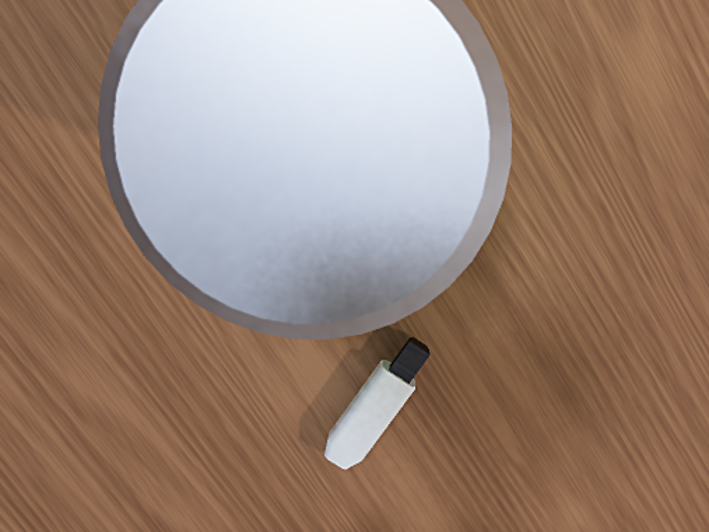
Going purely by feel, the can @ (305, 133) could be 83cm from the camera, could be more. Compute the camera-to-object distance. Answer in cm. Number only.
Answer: 12.1
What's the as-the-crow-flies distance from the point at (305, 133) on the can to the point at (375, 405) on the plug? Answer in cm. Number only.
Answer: 14.5
